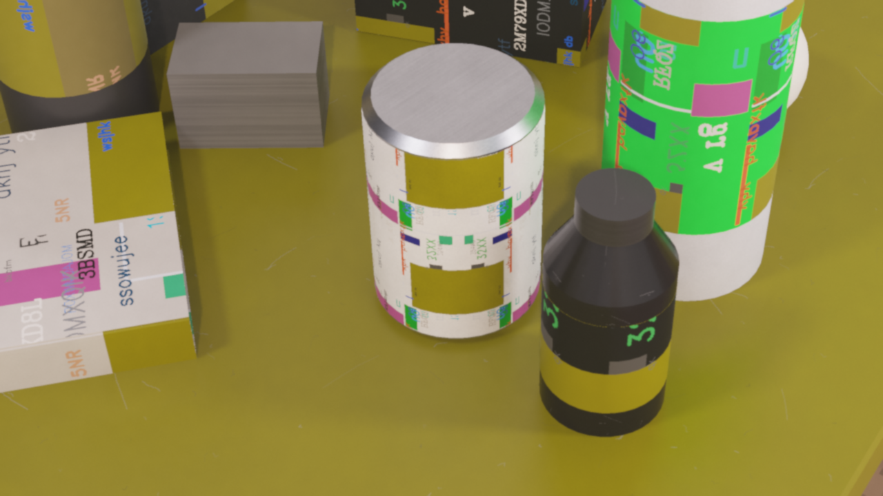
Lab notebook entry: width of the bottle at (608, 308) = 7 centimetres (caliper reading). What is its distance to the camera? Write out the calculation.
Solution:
True size ≈ 7.0 cm (as stated)
Opposite edges: (541, 299), (674, 305)
Apparent size = √((674 − 541)² + (305 − 299)²) = 133 px
Focal length ≈ 1540 px
Distance from the camera = focal length × true size / apparent size = 1540 × 7.0 / 133 = 81.1 cm
